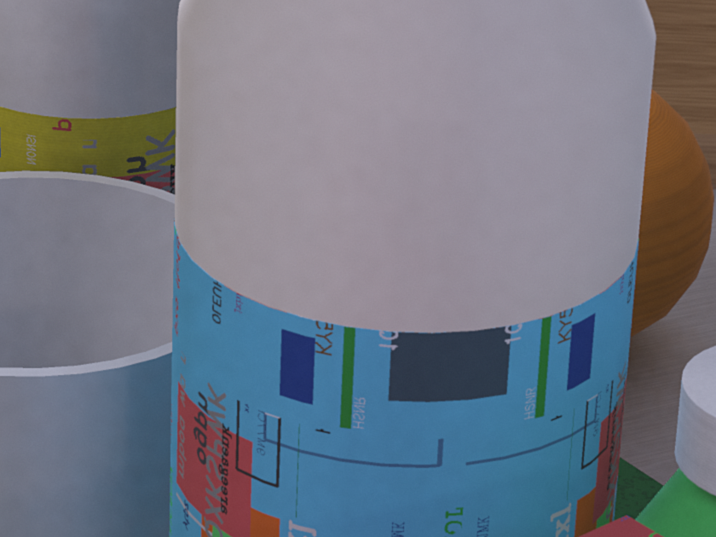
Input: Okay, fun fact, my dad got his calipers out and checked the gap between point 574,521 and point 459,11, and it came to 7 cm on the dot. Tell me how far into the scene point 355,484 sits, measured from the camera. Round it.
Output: 38 cm
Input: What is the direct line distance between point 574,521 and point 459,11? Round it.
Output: 7 cm
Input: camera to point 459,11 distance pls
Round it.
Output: 36 cm
